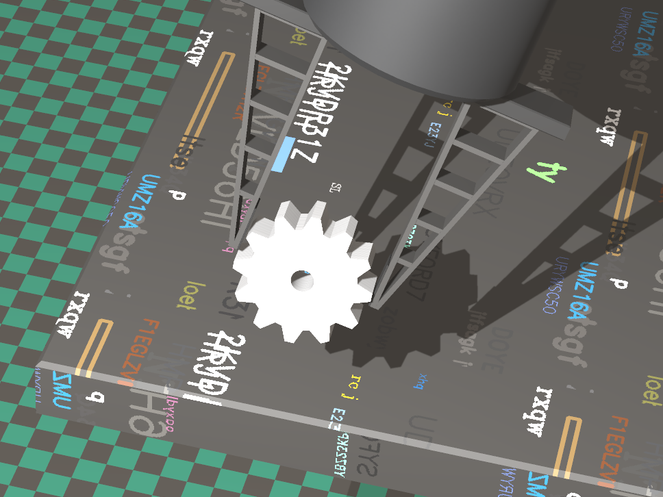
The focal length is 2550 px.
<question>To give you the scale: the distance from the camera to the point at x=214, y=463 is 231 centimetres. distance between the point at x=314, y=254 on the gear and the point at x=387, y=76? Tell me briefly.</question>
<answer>Straight line: 9.2 centimetres.</answer>
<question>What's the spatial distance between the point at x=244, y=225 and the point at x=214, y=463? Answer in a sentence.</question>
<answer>It comes to 141.1 centimetres.</answer>
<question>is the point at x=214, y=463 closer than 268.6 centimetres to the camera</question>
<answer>yes</answer>
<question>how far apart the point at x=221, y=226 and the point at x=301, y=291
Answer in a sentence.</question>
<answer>It comes to 17.3 centimetres.</answer>
